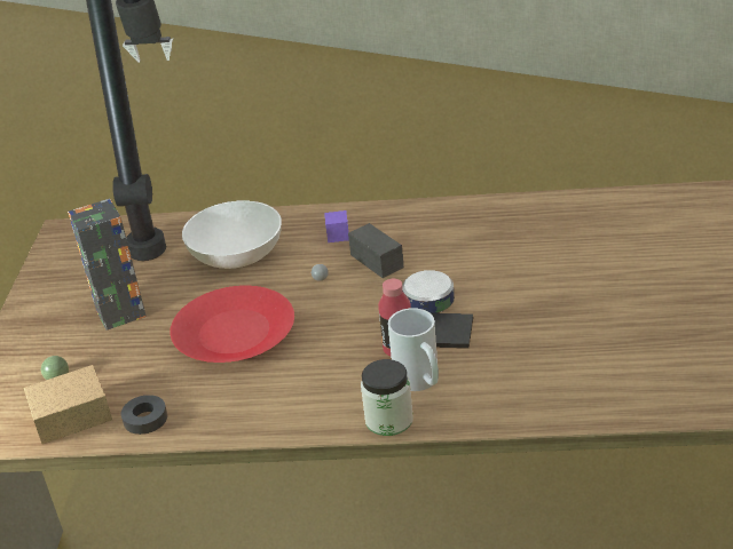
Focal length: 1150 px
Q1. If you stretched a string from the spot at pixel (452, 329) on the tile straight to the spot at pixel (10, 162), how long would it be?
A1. 2.99 meters

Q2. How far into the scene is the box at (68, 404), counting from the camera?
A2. 1.7 meters

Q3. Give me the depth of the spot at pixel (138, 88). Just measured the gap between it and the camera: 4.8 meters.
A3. 4.8 meters

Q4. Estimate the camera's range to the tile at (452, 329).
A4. 1.83 meters

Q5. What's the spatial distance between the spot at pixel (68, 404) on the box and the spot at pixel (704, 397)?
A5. 0.93 meters

